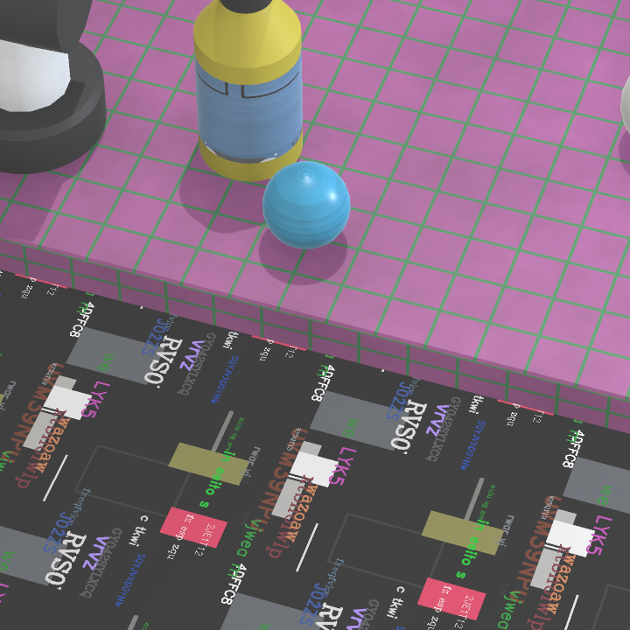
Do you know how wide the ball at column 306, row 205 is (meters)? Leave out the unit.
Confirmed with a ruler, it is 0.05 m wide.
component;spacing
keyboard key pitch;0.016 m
0.05

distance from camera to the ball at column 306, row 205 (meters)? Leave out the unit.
1.7

